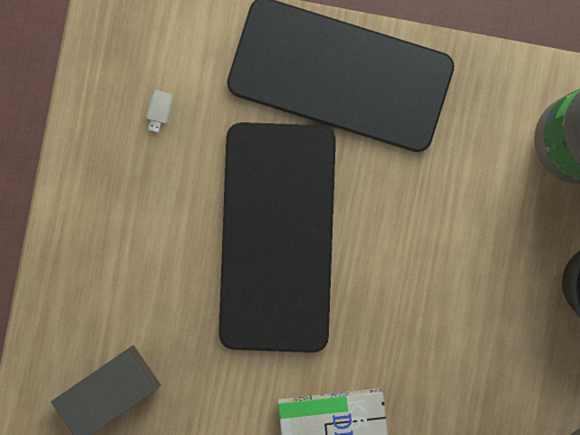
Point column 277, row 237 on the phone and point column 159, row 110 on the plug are 0.12 m apart.
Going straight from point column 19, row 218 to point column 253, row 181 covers 0.92 m.
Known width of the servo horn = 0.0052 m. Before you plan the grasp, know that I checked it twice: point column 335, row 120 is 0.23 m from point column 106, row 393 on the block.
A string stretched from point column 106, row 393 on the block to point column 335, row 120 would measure 0.23 m.
